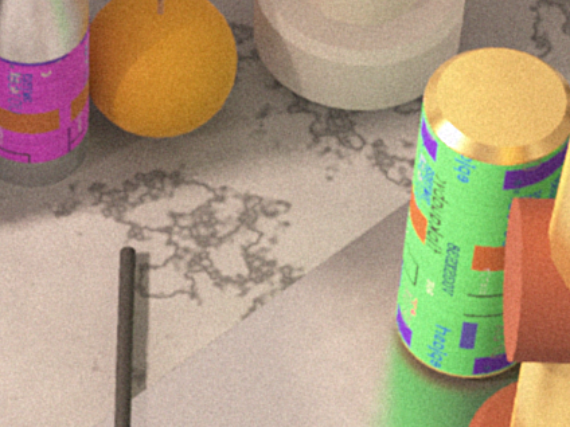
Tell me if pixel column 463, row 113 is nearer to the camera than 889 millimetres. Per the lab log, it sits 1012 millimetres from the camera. nope
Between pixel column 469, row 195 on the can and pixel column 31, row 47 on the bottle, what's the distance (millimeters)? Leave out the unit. 159
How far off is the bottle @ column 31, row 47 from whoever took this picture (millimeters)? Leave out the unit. 1080
